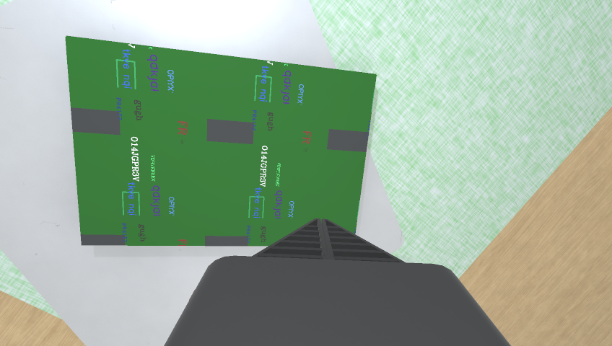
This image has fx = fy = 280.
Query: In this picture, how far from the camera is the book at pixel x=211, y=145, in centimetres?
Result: 24.6
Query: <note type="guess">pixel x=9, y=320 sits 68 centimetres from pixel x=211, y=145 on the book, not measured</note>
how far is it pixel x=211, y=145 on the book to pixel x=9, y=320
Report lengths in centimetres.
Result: 152.5
